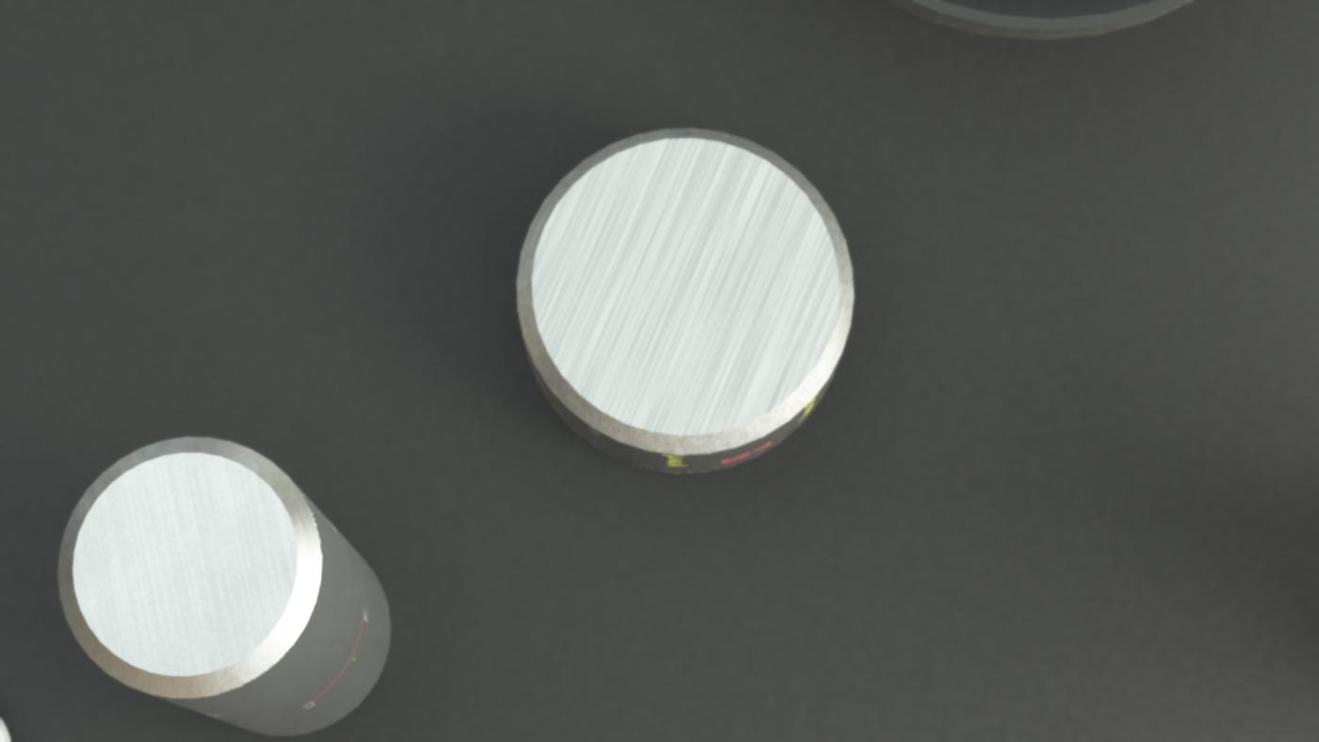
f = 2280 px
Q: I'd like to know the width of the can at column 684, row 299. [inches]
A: I'd estimate 3.3 in.
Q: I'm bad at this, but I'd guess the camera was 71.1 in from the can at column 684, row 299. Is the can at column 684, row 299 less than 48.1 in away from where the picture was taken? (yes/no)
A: yes
